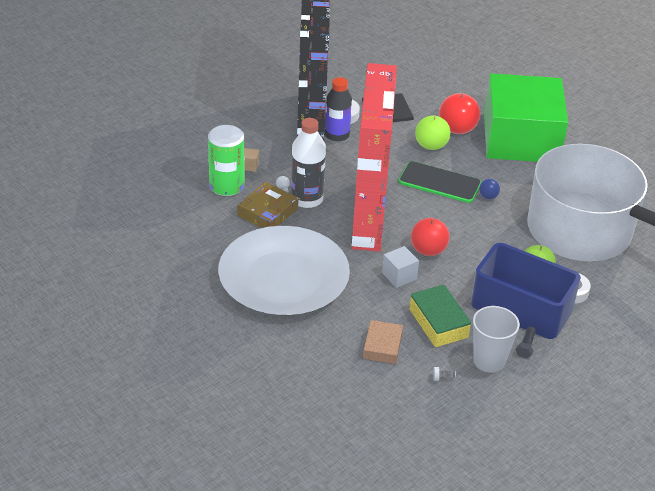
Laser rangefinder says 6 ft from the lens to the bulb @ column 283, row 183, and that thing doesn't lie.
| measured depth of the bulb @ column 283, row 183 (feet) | 6 |
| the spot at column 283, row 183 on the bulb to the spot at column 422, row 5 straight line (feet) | 2 |
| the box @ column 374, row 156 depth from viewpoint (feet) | 5 |
